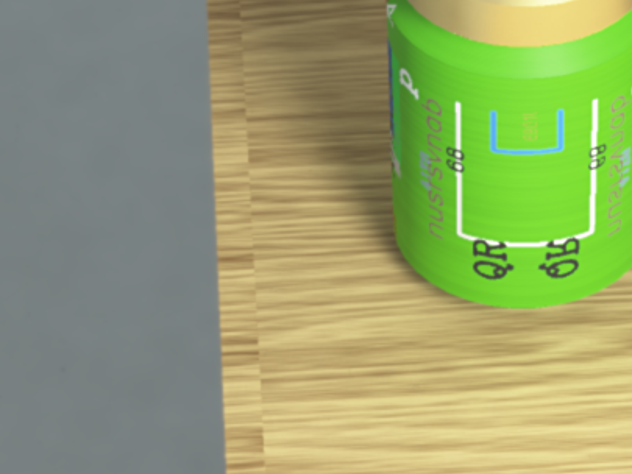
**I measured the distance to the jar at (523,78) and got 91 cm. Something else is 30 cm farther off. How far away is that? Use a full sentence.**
It works out to 121 cm.

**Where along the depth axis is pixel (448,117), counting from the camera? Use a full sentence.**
Seen from the camera, pixel (448,117) lies at a depth of 92.9 cm.

